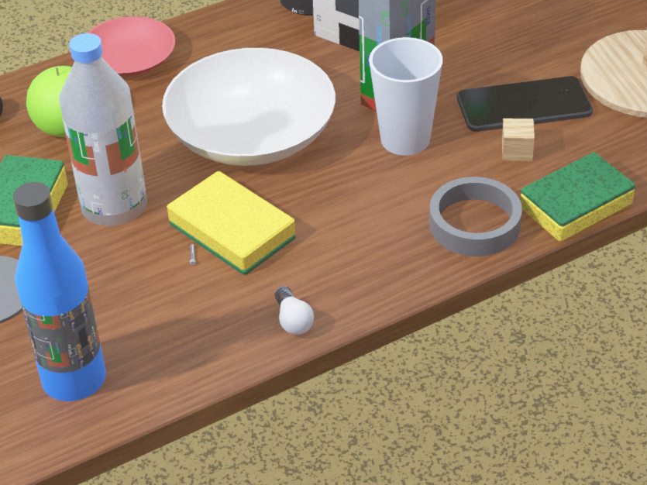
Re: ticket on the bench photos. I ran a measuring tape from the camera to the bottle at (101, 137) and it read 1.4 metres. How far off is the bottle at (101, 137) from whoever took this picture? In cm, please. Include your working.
Depth = 140.0 cm (from the question)
No estimate is needed, so the answer is 140.0 cm.
